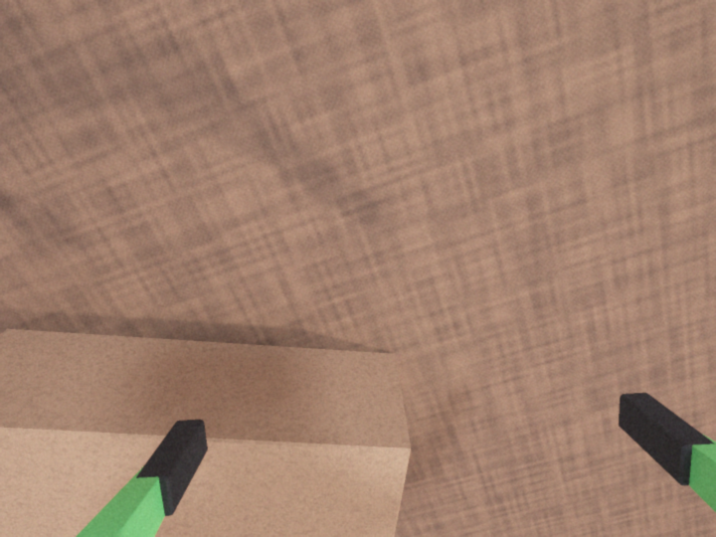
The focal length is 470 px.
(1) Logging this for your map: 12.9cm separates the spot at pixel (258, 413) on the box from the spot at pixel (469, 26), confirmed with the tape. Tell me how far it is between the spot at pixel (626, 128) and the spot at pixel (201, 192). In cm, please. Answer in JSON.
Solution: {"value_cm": 13.5}
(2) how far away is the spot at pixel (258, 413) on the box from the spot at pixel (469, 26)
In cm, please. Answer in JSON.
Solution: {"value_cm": 12.9}
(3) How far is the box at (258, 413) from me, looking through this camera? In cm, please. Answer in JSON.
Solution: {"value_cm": 14.2}
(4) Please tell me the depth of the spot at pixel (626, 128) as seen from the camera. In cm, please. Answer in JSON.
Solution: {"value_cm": 14.5}
